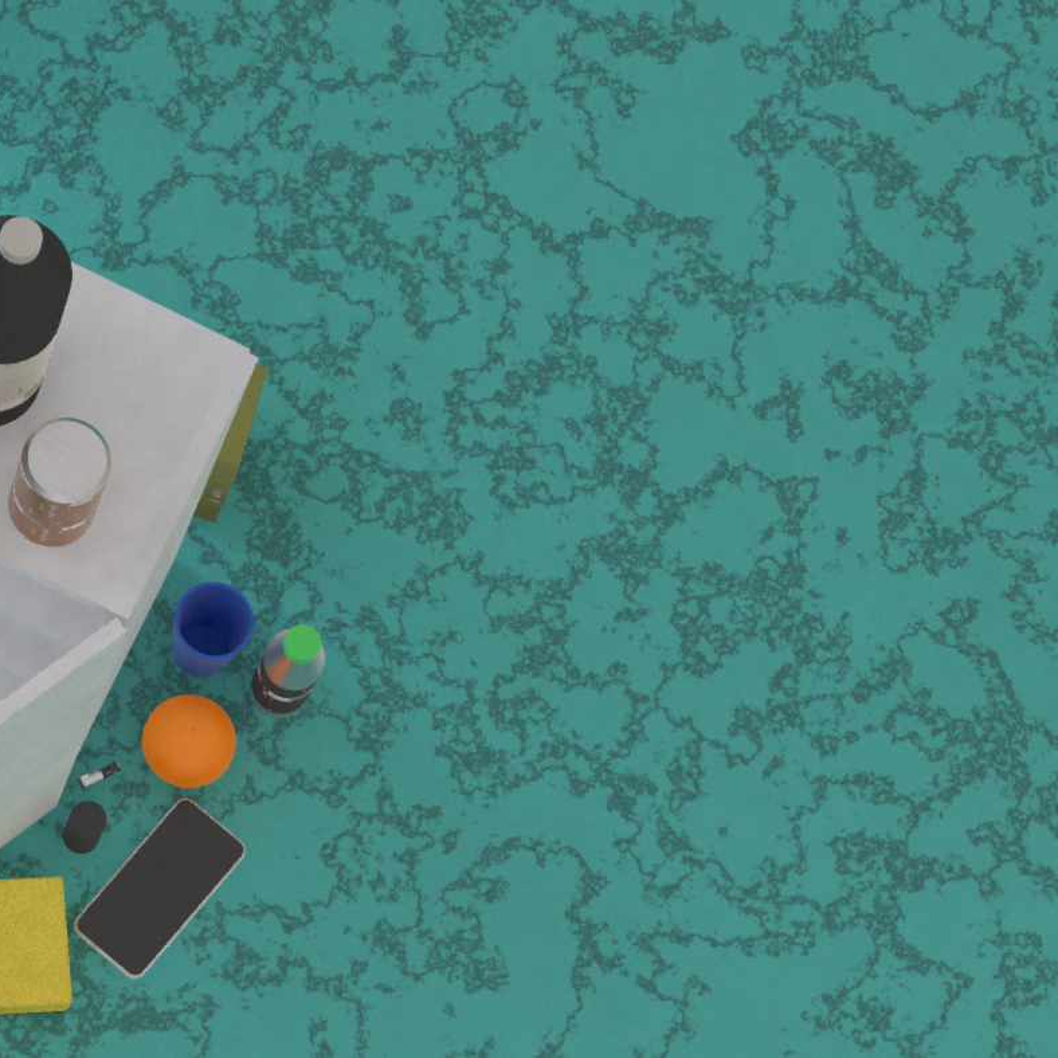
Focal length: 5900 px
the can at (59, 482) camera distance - 4.31m
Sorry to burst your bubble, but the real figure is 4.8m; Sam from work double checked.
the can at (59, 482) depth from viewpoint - 4.8m
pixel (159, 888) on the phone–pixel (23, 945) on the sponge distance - 0.15m
